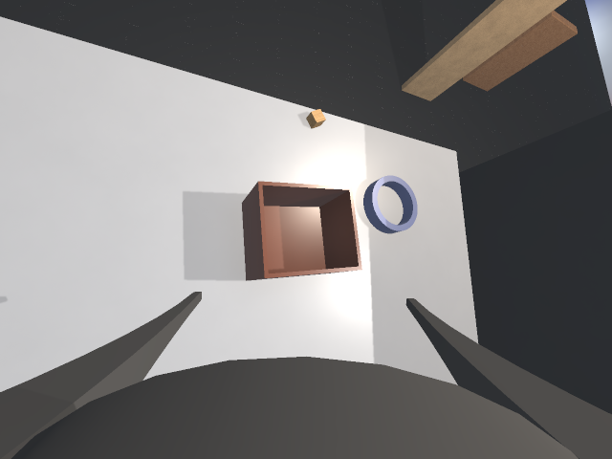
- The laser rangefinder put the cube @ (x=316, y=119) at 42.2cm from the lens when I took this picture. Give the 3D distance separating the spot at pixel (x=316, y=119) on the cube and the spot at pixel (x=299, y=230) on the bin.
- I get 17.1cm.
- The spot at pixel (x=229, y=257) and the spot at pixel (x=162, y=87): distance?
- I get 23.1cm.
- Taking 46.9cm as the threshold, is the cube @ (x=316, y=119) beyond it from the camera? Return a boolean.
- false
